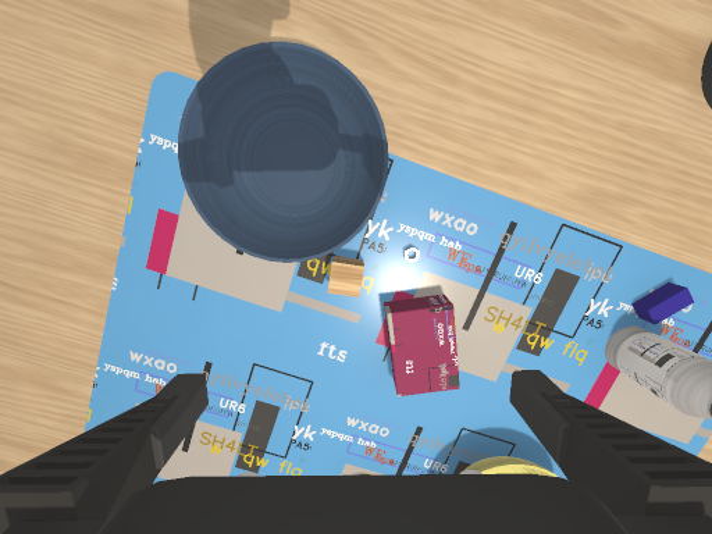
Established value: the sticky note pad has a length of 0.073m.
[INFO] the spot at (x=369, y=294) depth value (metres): 0.313
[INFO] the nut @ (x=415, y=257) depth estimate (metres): 0.3
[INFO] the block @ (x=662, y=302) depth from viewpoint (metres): 0.298
